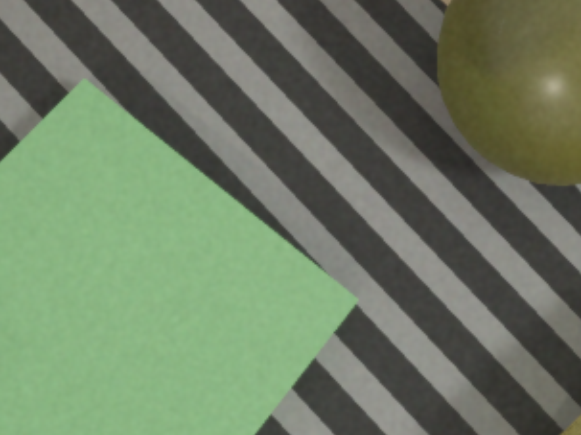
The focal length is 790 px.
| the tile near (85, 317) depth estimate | 19.6 centimetres |
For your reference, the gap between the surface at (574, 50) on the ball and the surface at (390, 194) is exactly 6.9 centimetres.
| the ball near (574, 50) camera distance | 17.2 centimetres |
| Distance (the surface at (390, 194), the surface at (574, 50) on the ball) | 6.9 centimetres |
